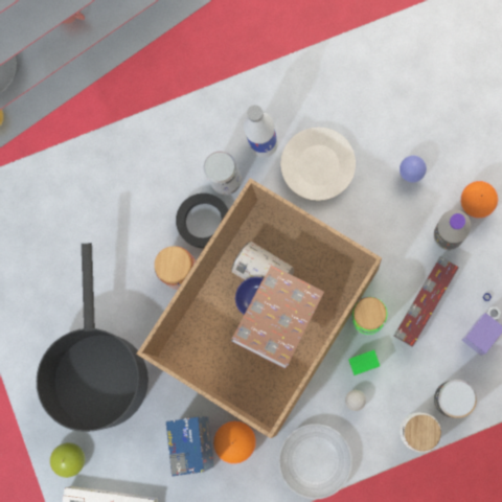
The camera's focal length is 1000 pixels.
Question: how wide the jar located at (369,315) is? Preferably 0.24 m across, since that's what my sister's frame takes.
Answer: ~0.07 m.

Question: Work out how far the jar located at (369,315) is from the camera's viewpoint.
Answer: ~1.96 m.

